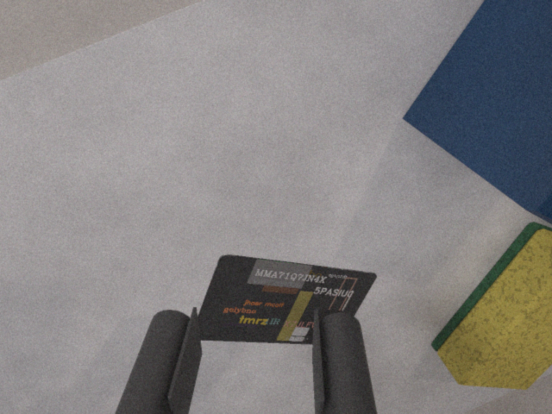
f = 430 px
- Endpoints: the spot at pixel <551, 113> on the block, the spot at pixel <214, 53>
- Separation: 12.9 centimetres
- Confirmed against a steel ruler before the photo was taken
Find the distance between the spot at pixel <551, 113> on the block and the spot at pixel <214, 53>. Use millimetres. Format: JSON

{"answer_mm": 129}

